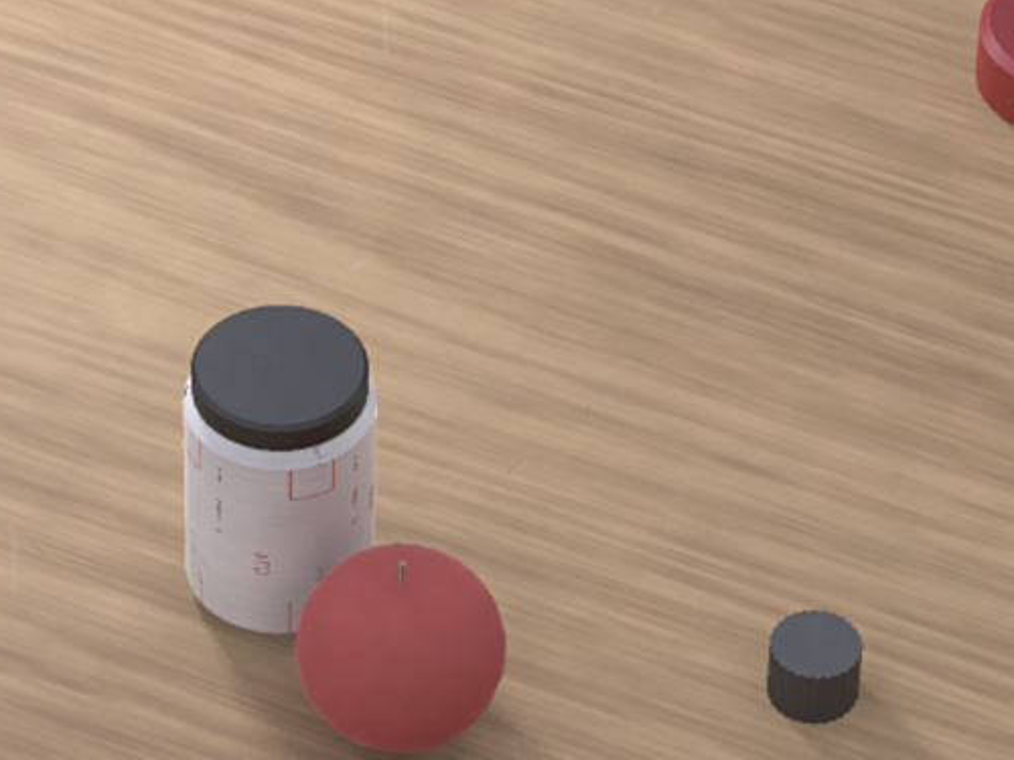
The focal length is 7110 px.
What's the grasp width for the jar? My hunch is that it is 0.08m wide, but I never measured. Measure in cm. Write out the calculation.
Depth ~ 272.9 cm
Opposite edges: (185, 468), (374, 468)
Size in pixels = 374 - 185 = 189 px
Real size = depth * size in pixels / focal length = 272.9 * 189 / 7110 = 7.3 cm
